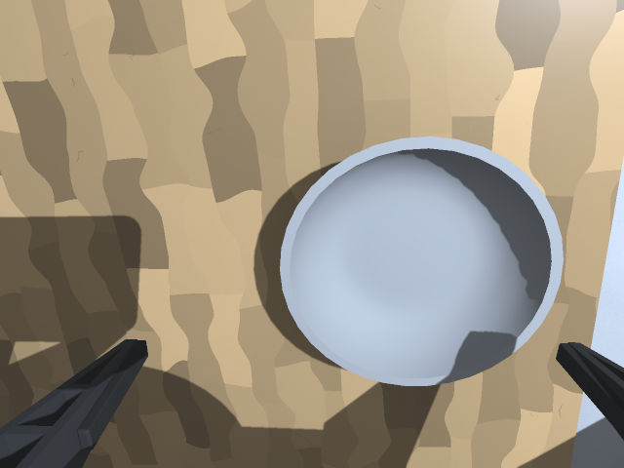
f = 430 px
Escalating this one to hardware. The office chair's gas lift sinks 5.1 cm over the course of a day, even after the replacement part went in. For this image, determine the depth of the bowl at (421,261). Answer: 13.9 cm
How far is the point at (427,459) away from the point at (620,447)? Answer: 7.3 cm
